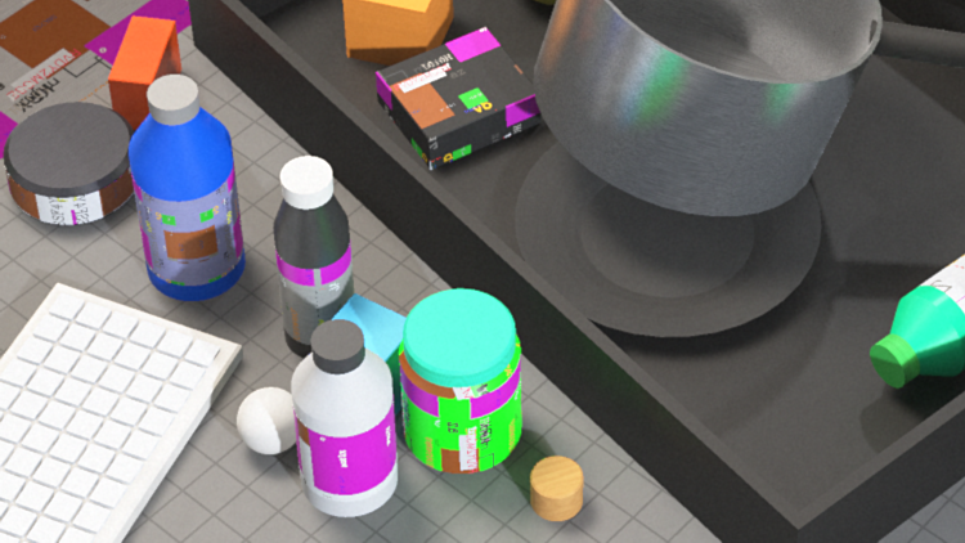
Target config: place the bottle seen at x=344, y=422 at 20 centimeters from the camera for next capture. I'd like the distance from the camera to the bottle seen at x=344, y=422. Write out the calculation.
Real span ≈ 5.5 cm
Edge pixels: (295, 421), (392, 414)
Span in the image = √((392 - 295)² + (421 - 414)²) = 97 px
Focal length ≈ 2780 px
Distance from the camera = focal length × real span / span in the image = 2780 × 5.5 / 97 = 157.6 cm
